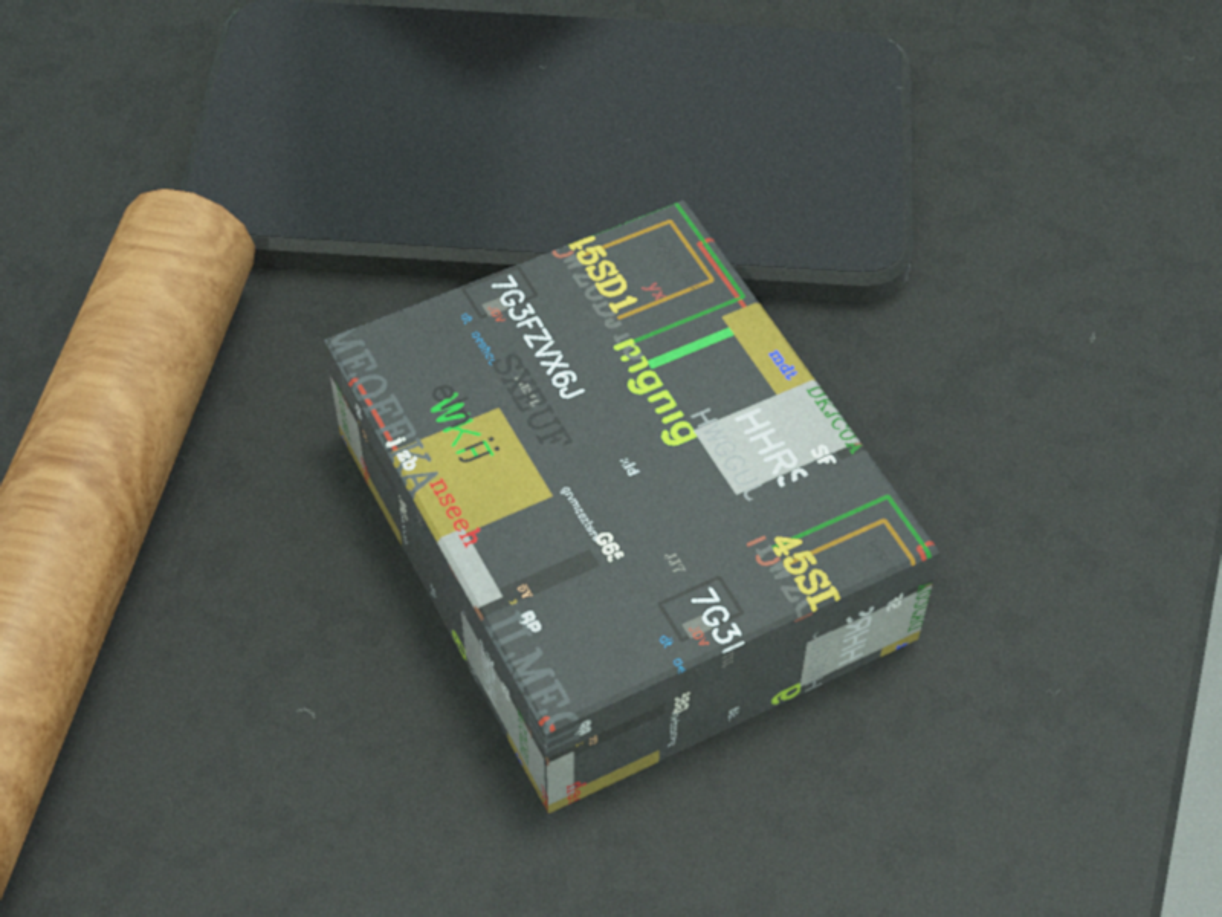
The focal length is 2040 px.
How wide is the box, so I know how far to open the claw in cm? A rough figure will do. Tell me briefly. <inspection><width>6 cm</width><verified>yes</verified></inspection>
According to the information above, 6 cm.

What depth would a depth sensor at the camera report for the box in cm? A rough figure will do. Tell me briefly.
27 cm from the camera.

